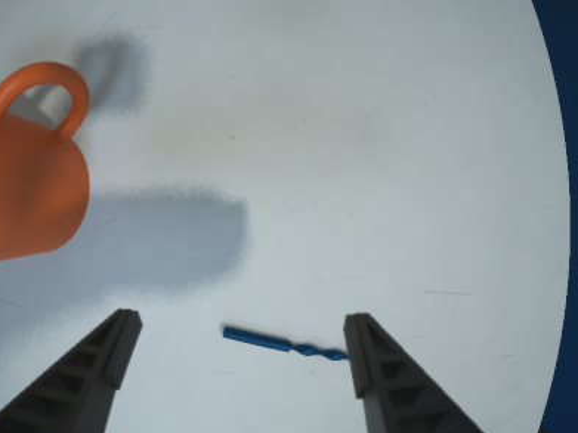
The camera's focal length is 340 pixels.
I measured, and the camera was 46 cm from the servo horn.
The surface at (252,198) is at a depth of 19 cm.
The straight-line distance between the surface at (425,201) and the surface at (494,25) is 15 cm.
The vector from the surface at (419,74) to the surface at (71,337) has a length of 28 cm.
